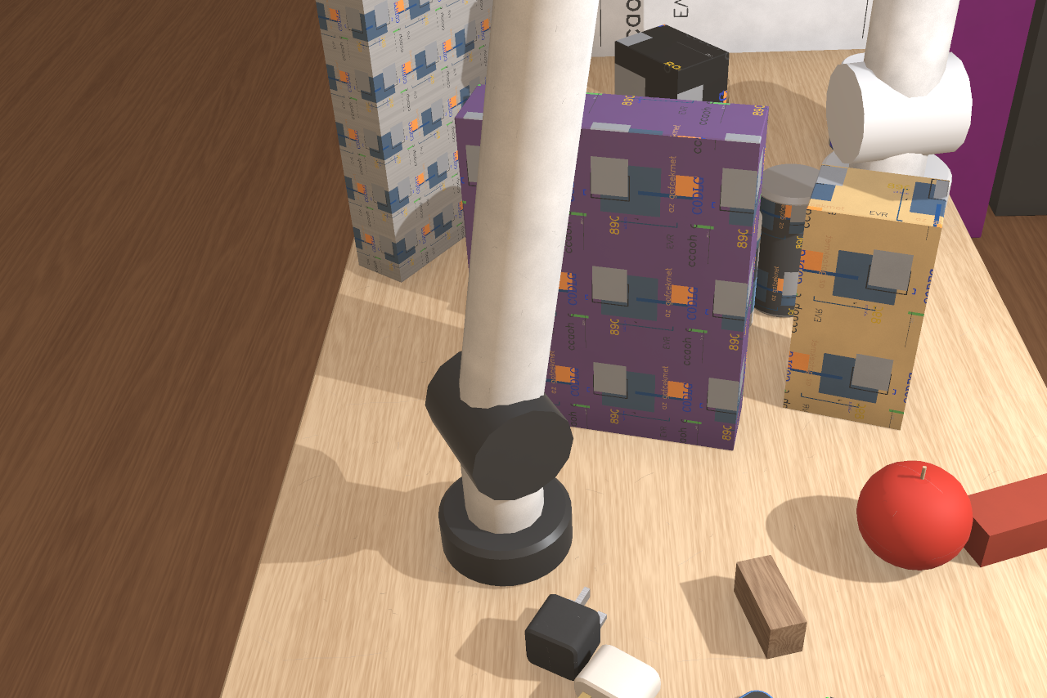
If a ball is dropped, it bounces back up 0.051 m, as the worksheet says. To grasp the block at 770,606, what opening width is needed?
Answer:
Around 0.033 m, I'd say.
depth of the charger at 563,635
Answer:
Roughly 0.707 m from the viewpoint.
